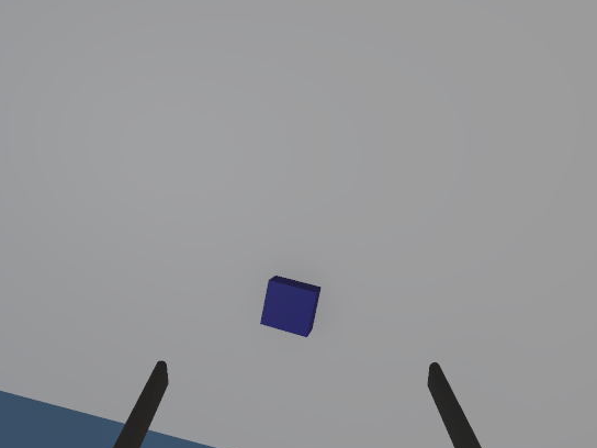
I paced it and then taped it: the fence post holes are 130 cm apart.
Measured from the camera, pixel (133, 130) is 19 cm away.
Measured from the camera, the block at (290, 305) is 16.9 cm away.
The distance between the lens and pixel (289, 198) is 17.6 cm.
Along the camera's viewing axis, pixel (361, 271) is 17.1 cm out.
